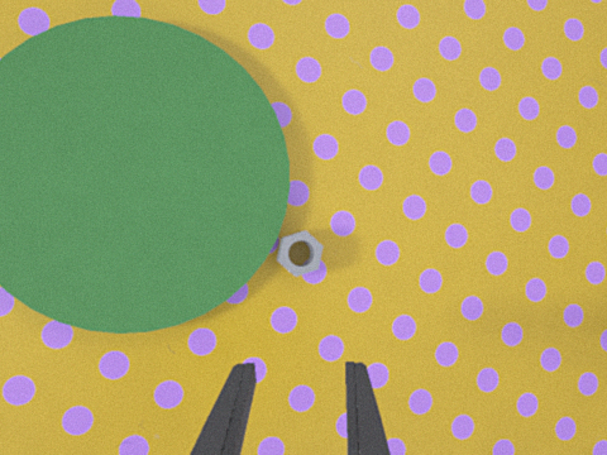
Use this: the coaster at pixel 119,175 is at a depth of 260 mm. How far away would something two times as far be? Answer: 520 mm
